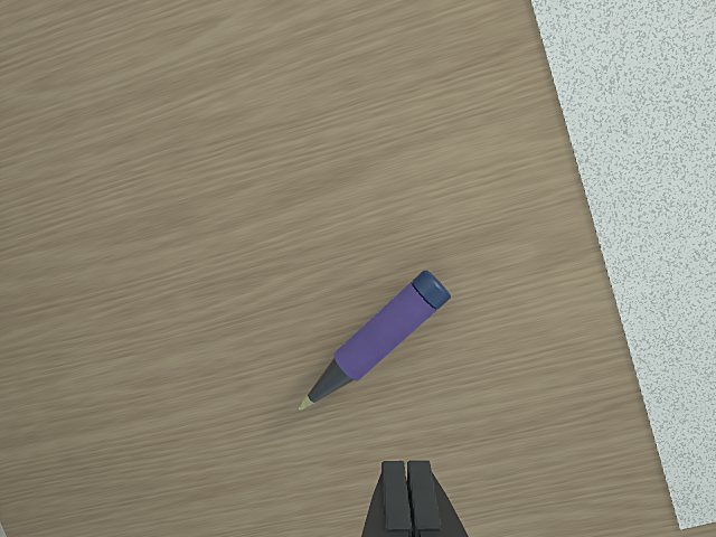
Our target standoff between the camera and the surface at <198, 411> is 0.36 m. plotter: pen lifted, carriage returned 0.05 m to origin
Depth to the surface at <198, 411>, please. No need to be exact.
0.27 m
